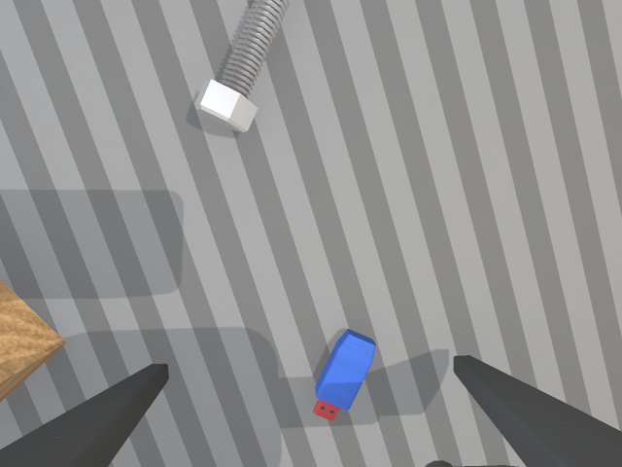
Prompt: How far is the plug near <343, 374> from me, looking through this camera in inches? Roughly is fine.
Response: 4 inches.

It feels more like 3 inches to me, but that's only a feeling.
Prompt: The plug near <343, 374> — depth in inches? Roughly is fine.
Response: 4 inches.

